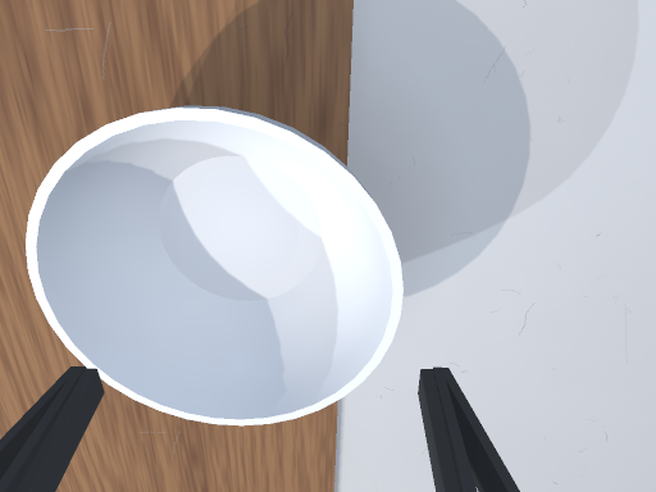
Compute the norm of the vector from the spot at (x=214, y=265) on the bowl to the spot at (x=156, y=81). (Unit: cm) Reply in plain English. The distance is about 6.6 cm.
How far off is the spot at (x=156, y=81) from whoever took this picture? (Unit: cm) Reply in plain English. 16.6 cm.
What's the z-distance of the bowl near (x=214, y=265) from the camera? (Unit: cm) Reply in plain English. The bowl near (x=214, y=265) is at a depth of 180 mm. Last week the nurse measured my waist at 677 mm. I'll go with the given 18 cm.
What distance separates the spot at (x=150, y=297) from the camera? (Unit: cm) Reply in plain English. 17.7 cm from the camera.
